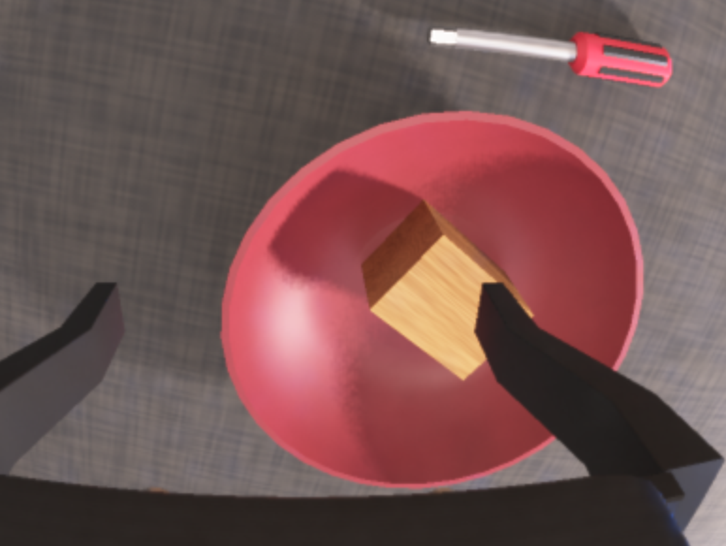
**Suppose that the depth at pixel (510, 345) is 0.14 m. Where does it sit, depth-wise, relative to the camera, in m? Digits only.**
0.14

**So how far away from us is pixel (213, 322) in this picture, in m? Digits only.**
0.31

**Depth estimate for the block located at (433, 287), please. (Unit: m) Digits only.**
0.253

